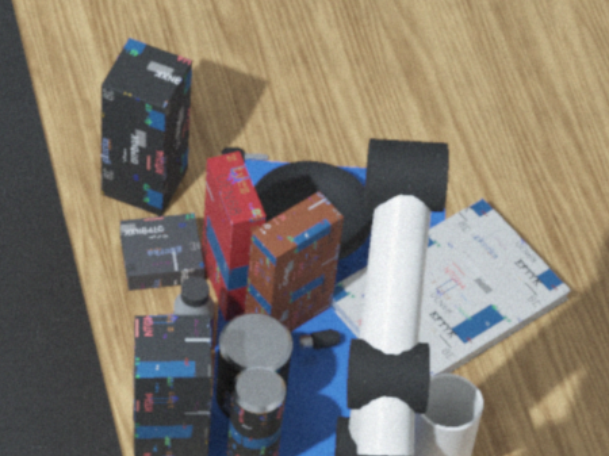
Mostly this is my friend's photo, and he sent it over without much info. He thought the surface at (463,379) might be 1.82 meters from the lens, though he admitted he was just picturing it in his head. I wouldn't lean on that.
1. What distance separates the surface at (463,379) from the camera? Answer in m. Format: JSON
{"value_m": 2.41}
